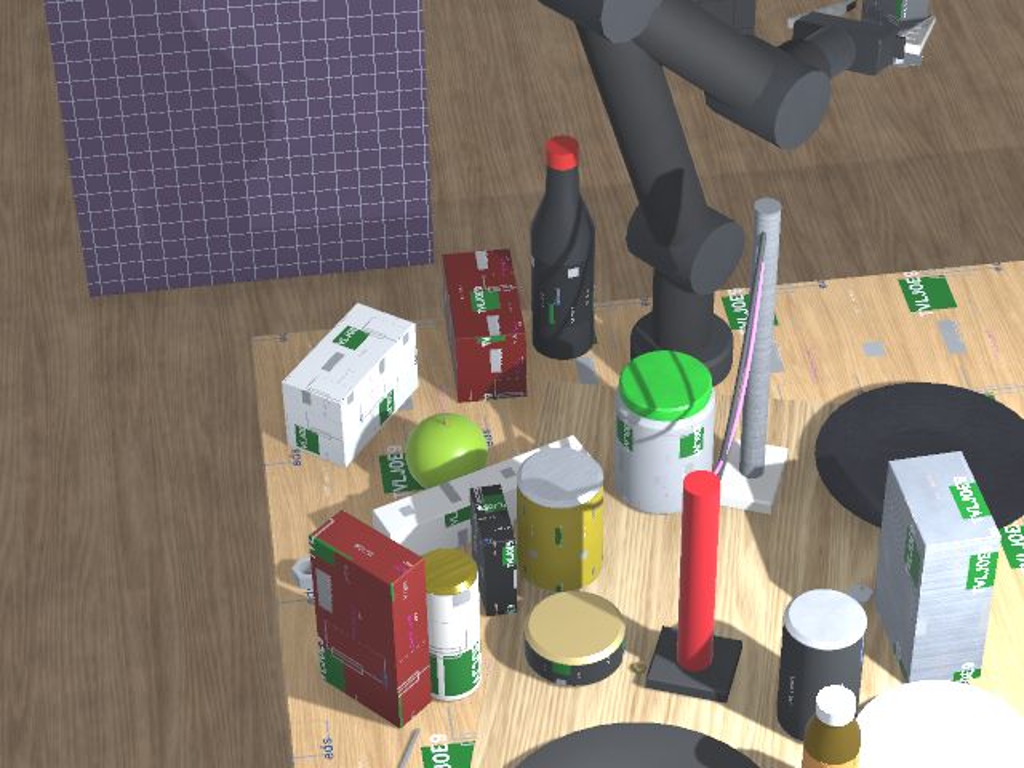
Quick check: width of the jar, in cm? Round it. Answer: The true width of the jar is 9 cm.
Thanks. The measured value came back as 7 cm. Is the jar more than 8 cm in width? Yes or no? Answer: No
